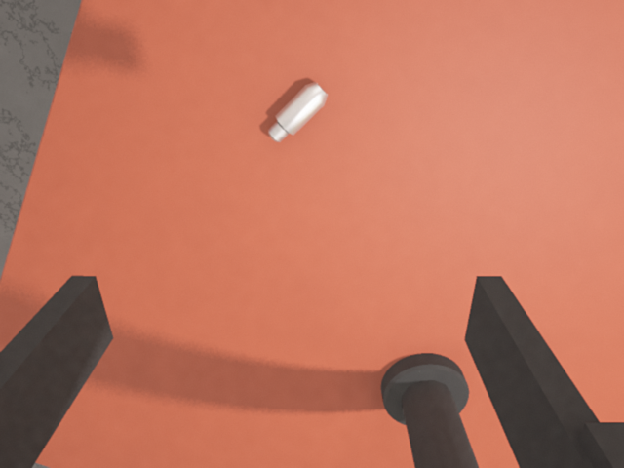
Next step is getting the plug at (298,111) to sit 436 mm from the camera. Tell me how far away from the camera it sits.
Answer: Approx. 328 mm.
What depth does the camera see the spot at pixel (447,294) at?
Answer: Approx. 422 mm.
